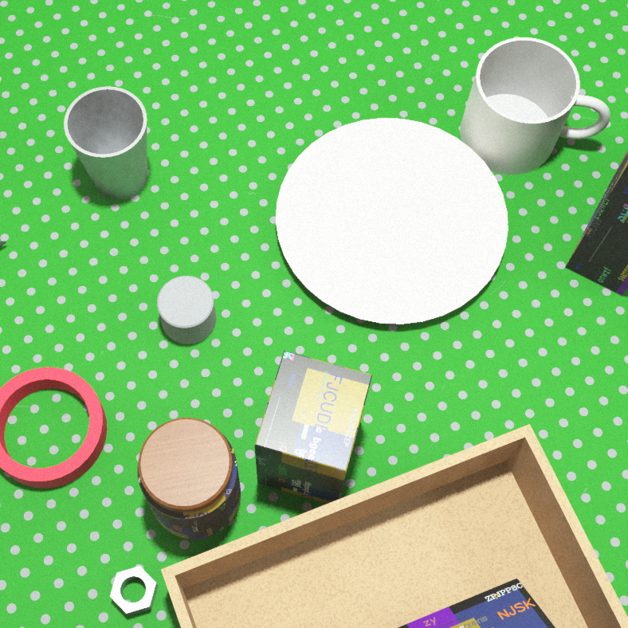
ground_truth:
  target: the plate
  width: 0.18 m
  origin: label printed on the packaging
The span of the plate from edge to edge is 0.18 m.
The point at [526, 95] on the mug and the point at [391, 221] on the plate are 0.164 m apart.
